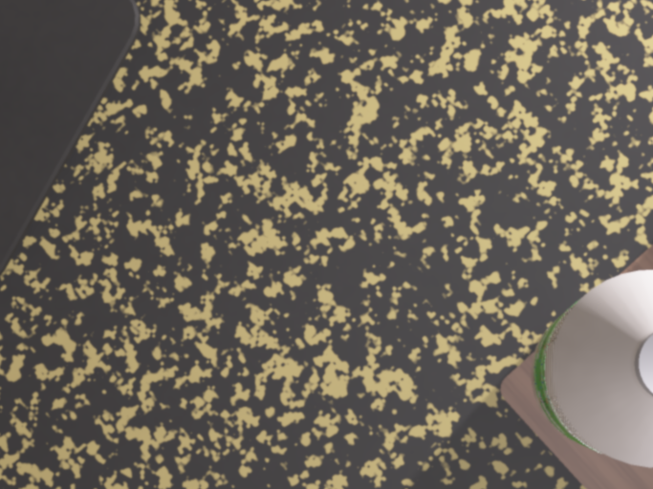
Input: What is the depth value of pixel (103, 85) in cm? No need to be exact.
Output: roughly 93 centimetres
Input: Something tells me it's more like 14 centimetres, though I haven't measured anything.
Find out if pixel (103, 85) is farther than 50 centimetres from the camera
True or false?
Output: true
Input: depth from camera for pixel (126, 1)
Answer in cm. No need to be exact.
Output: roughly 93 centimetres
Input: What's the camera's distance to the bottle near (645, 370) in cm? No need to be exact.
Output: roughly 58 centimetres
